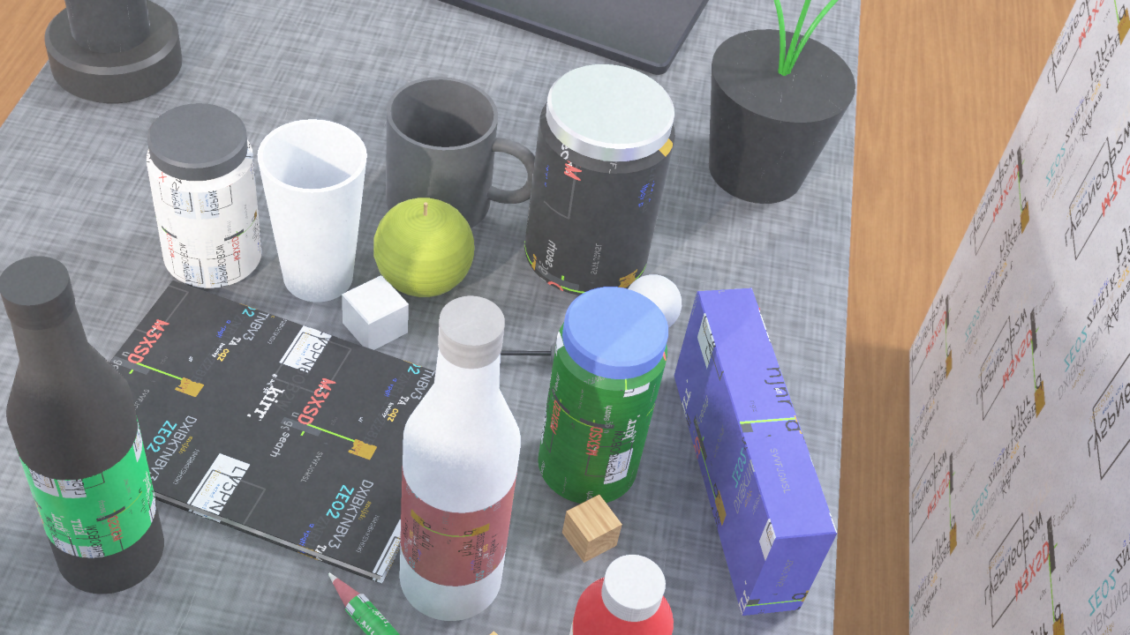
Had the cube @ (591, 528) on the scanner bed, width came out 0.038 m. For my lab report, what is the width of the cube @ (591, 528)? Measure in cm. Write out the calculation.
Real size = 3.8 cm (from the question)
No estimate is needed, so the answer is 3.8 cm.
